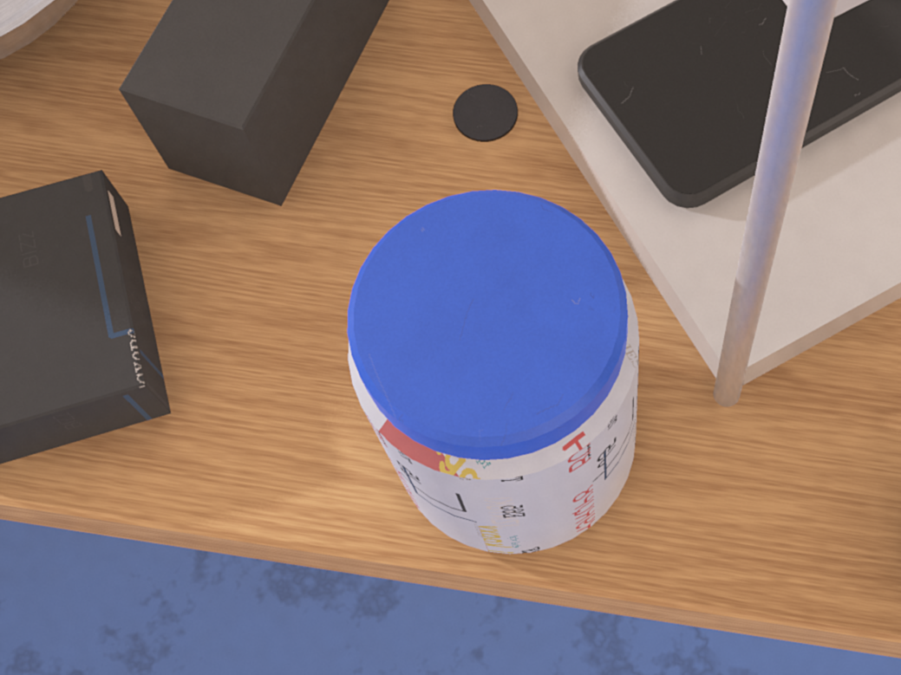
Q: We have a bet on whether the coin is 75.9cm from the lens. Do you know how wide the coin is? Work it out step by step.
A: Distance from the camera ≈ 49.2 cm
Opposite edges: (453, 113), (517, 113)
Span in pixels = 517 - 453 = 64 px
Focal length ≈ 1310 px
Real span = distance from the camera · span in pixels / focal length = 49.2 · 64 / 1310 = 2.4 cm
